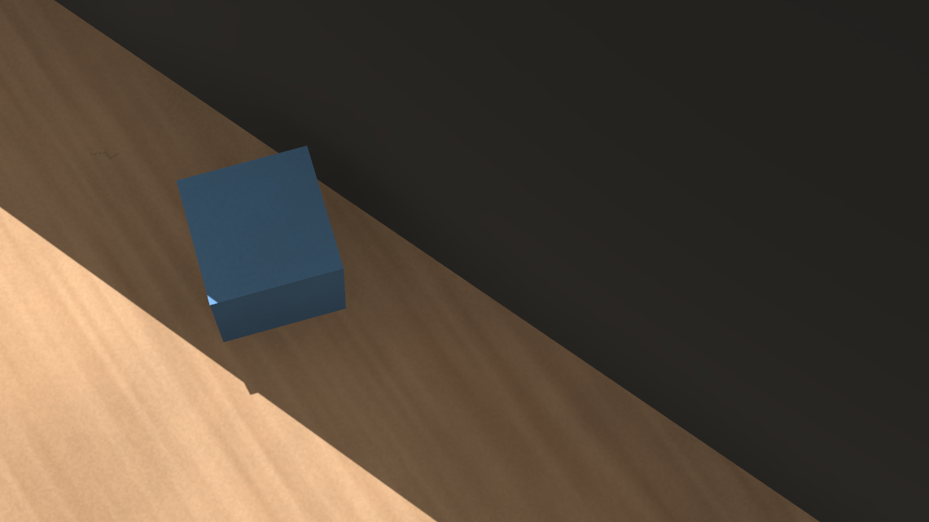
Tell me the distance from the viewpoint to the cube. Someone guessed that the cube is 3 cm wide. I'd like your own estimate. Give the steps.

Physical span ≈ 2.7 cm
Edges: (198, 261), (330, 225)
Span in pixels = sqrt((330 - 198)^2 + (261 - 225)^2) = 137 px
Focal length ≈ 1390 px
Depth = focal length * physical span / span in pixels = 1390 * 2.7 / 137 = 27.4 cm
